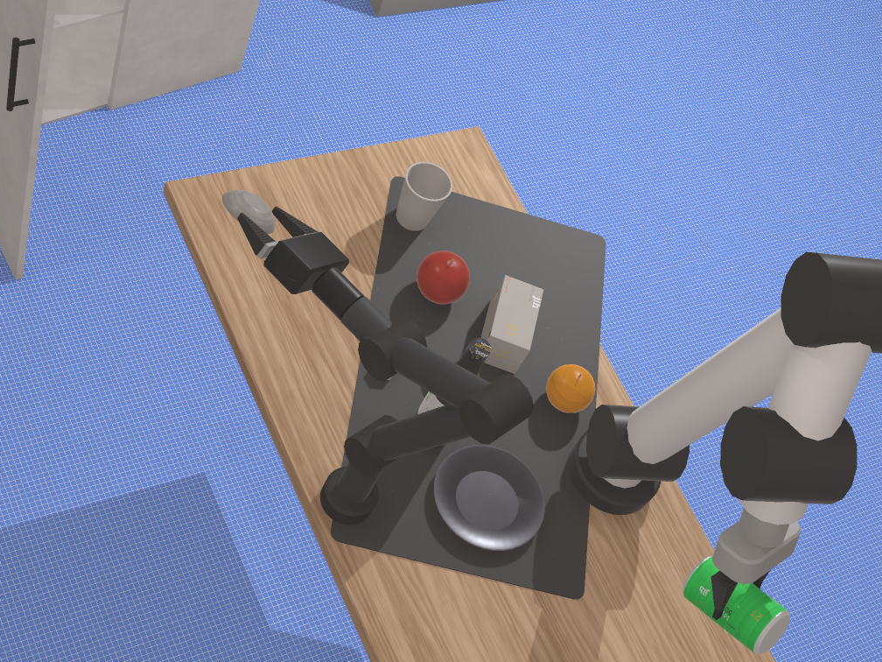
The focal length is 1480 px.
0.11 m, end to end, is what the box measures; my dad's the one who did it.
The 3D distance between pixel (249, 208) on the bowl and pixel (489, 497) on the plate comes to 0.45 m.
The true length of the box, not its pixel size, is 0.11 m.
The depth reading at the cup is 1.87 m.
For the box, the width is 0.06 m.
